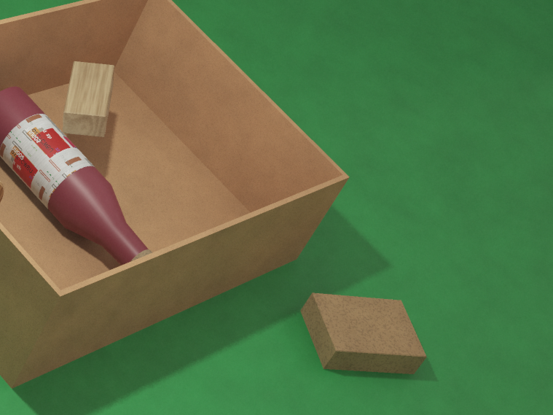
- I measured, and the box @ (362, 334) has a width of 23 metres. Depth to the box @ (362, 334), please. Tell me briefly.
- The camera is 1.63 metres from the box @ (362, 334).
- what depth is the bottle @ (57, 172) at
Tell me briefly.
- The bottle @ (57, 172) sits about 1.57 metres away.
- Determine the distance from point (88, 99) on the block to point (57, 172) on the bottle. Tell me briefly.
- About 0.09 metres apart.
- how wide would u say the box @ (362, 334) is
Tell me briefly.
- It looks closer to 0.11 metres, so I'd double-check that 23 metres.
